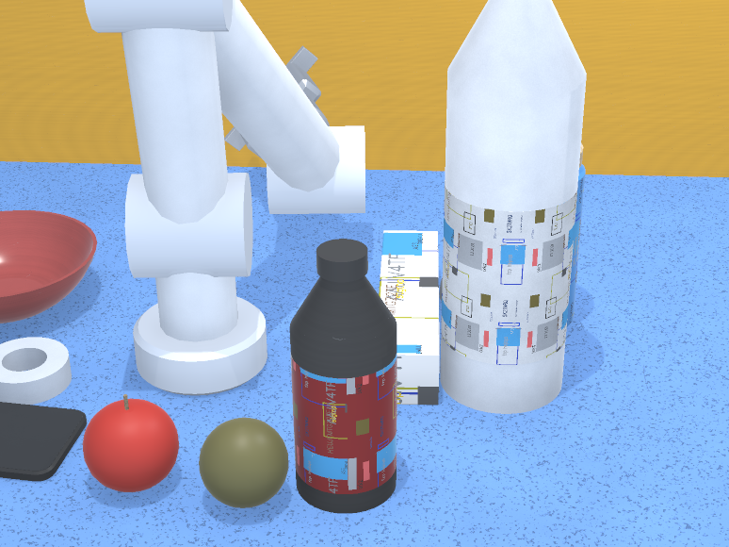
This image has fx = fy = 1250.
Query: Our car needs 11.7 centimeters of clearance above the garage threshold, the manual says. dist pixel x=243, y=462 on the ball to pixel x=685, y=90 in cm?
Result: About 78.8 centimeters.
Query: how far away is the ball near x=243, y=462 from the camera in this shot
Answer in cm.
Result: About 75 centimeters.
